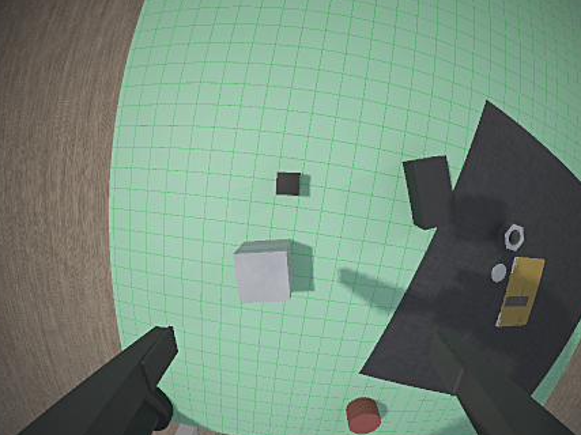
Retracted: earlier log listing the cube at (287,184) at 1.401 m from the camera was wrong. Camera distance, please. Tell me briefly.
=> About 0.231 m from the camera.
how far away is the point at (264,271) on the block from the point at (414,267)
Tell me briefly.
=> 0.141 m
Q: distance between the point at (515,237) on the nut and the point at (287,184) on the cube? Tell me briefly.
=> About 0.236 m apart.
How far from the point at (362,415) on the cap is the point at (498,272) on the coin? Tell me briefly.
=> Approximately 0.214 m.
